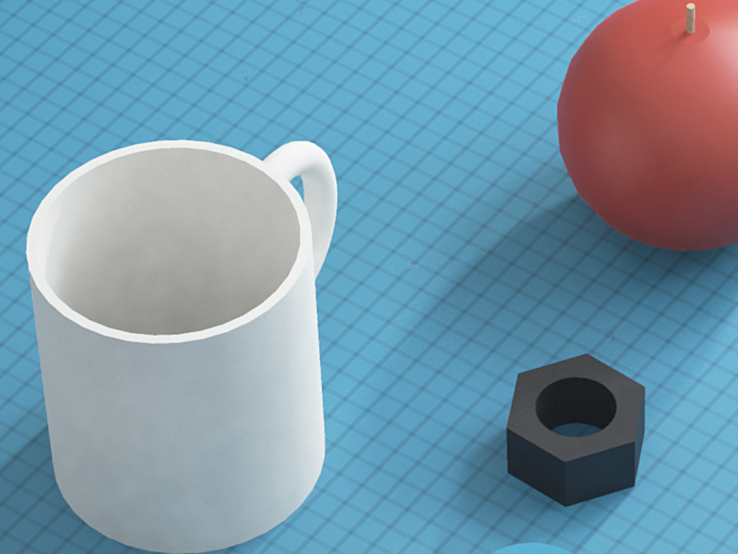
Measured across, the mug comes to 8 centimeters.
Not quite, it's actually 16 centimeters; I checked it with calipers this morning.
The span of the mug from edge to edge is 16 centimeters.
